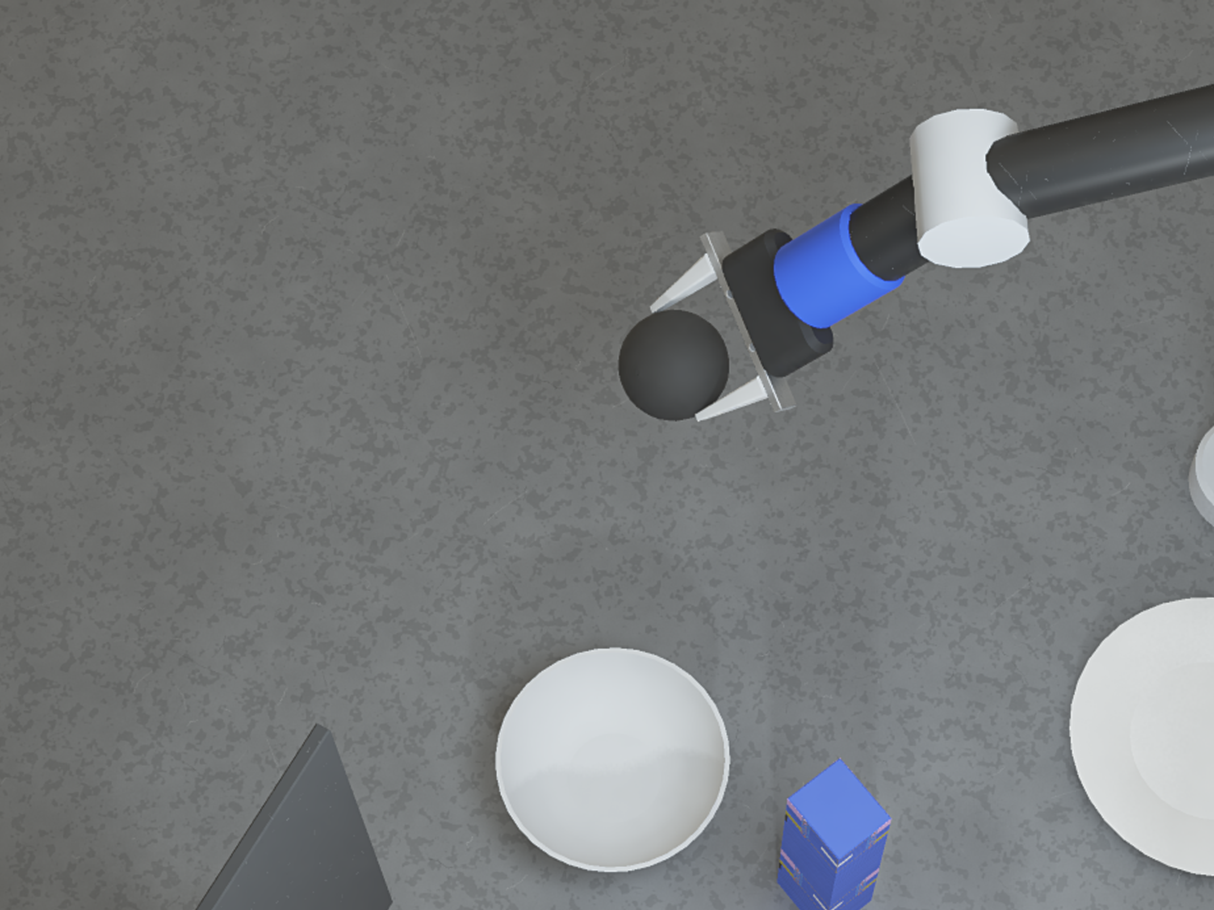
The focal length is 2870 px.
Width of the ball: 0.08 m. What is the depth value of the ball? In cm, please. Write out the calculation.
Real size = 8.0 cm (from the question)
Endpoints: (619, 365), (728, 365)
Size in the image = 728 − 619 = 109 px
Depth = focal length × real size / size in the image = 2870 × 8.0 / 109 = 210.6 cm
